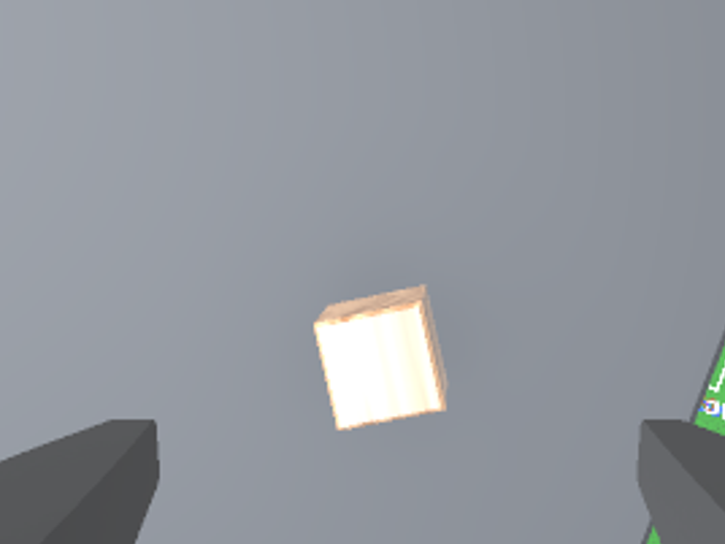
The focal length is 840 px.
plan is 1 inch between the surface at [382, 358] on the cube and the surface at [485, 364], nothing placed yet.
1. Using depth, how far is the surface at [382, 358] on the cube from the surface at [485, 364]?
Roughly 1.2 inches.
